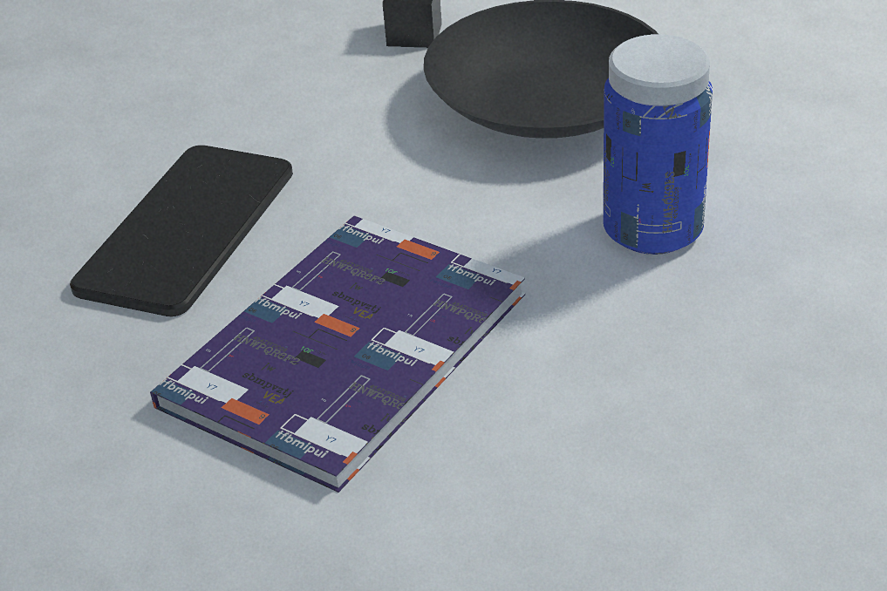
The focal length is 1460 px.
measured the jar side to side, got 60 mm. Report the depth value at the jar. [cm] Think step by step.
Real size ≈ 6.0 cm (as stated)
Endpoints: (603, 142), (708, 146)
Size in the image = √((708 − 603)² + (146 − 142)²) = 105 px
Distance = focal length × real size / size in the image = 1460 × 6.0 / 105 = 83.4 cm
